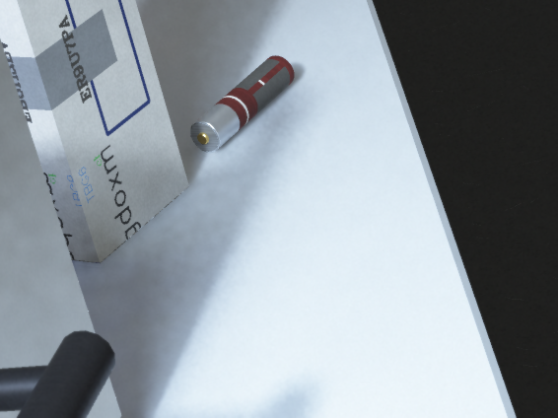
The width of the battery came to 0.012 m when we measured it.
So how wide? 0.012 m.
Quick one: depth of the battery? 0.735 m.
